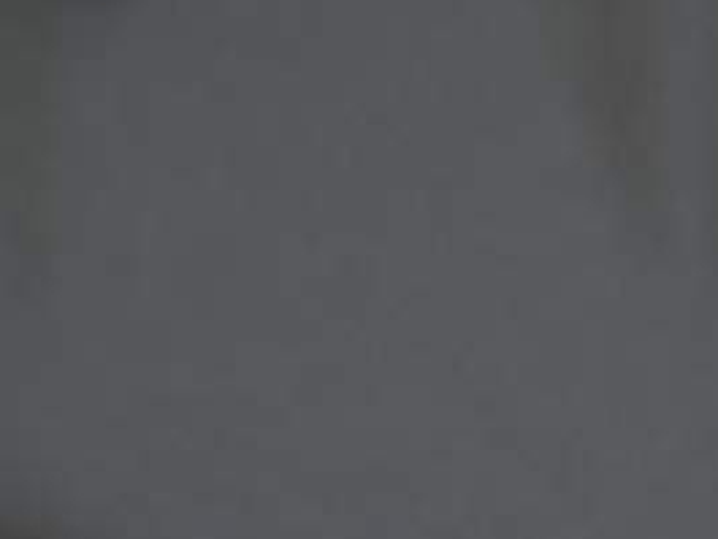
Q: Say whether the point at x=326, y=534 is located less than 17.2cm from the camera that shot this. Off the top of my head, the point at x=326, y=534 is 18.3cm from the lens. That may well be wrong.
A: yes
